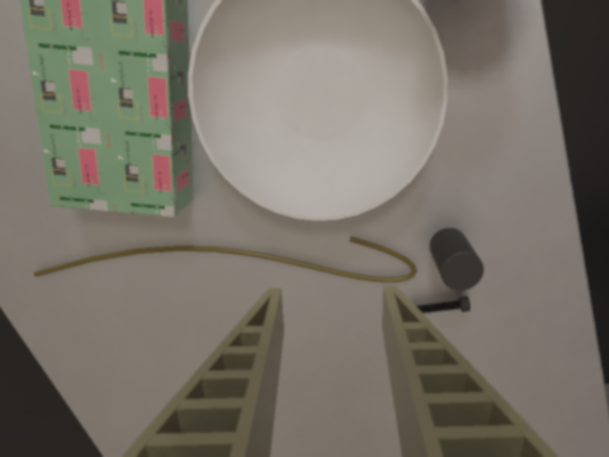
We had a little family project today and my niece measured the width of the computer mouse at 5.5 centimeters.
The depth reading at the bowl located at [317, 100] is 38.7 centimeters.
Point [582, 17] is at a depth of 111.3 centimeters.
